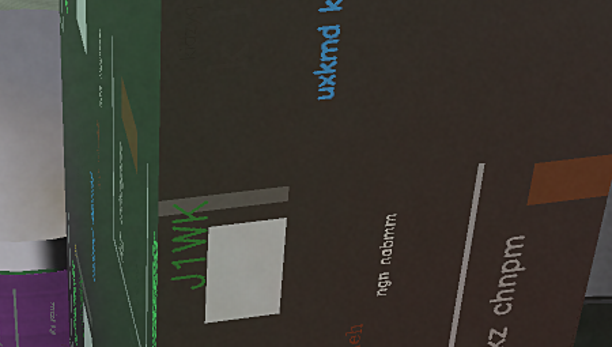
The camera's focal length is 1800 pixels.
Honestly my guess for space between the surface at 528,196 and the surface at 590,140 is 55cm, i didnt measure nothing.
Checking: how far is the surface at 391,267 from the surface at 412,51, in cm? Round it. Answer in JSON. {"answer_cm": 4}
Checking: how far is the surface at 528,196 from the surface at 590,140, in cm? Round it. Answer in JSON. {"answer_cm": 1}
